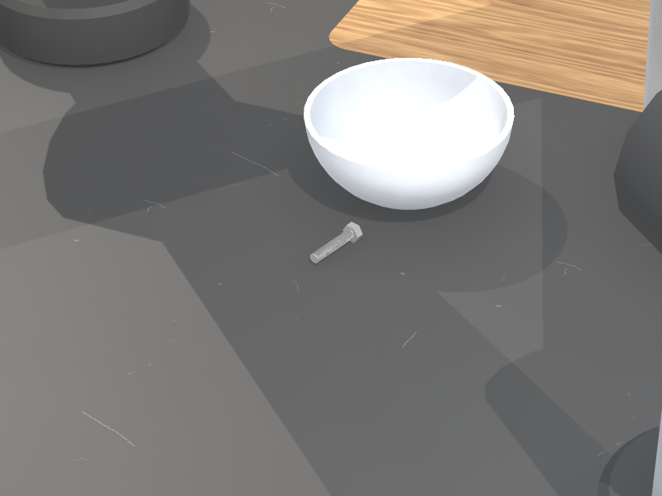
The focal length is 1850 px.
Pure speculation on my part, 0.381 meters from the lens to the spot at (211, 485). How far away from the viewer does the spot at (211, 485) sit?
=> 0.717 meters
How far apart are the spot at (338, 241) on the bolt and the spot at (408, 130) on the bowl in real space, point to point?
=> 0.093 meters
